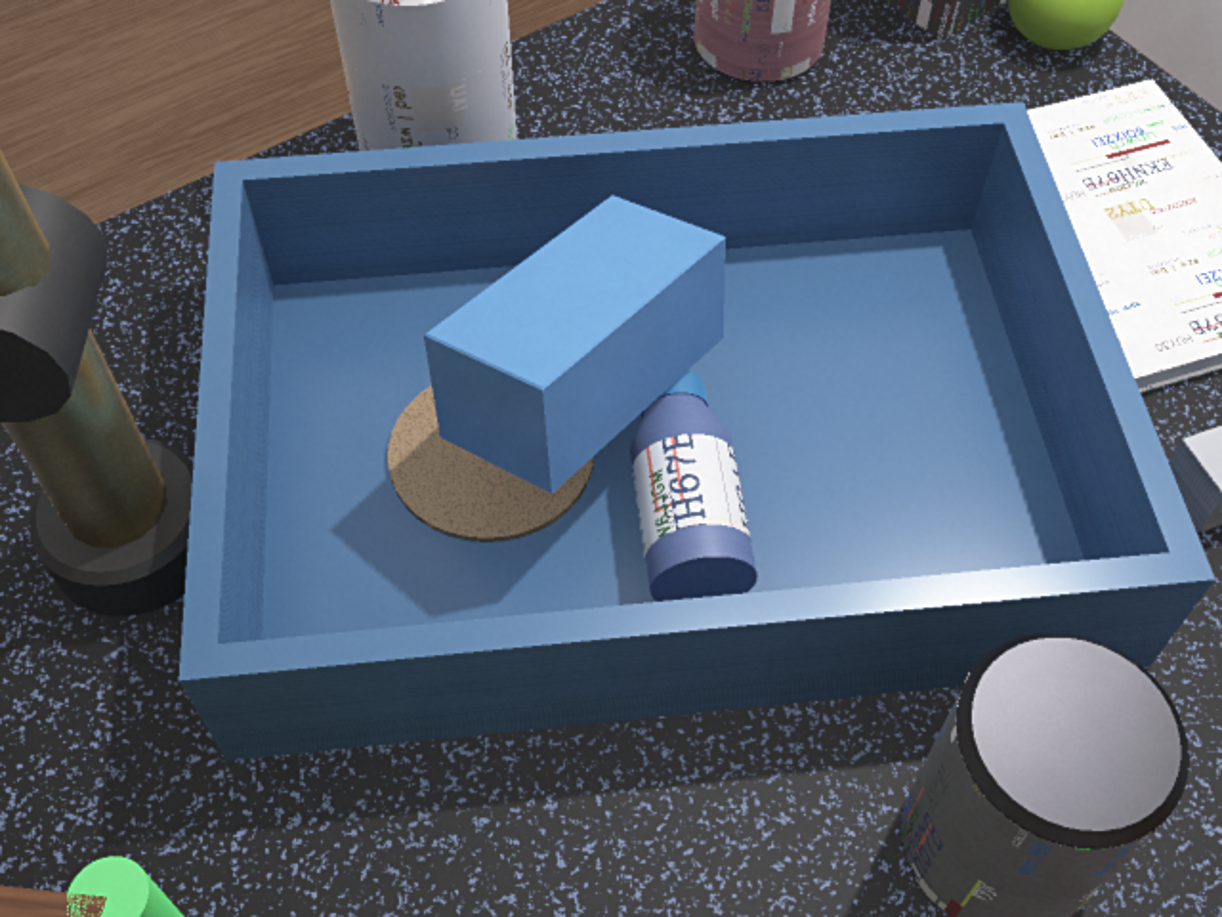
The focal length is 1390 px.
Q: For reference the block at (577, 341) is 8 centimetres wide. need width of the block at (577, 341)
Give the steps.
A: True size ≈ 8.0 cm (as stated)
Answer: 8.0 cm
